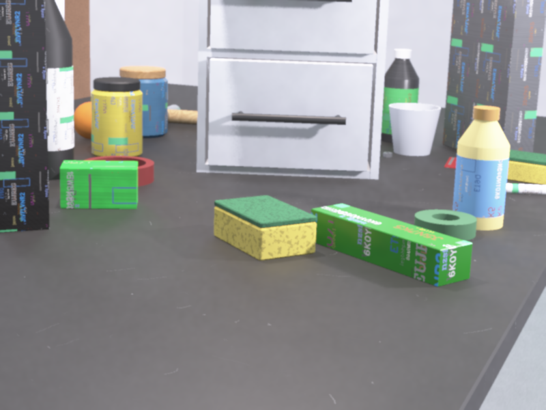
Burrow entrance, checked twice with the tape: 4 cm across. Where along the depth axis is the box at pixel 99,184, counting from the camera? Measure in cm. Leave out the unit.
119.2
